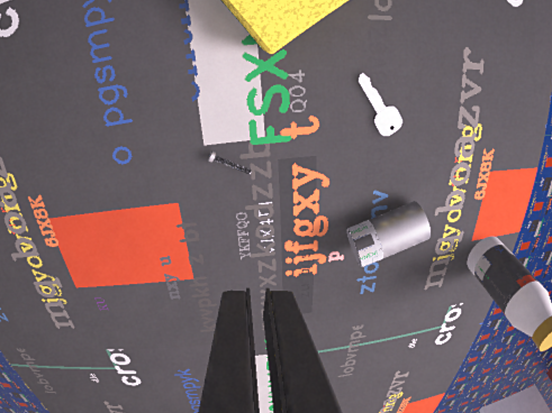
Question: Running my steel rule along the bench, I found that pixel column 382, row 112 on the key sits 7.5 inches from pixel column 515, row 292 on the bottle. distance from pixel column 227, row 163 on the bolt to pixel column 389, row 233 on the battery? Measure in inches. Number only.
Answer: 5

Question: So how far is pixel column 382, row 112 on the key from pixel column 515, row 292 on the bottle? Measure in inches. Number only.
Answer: 7.5

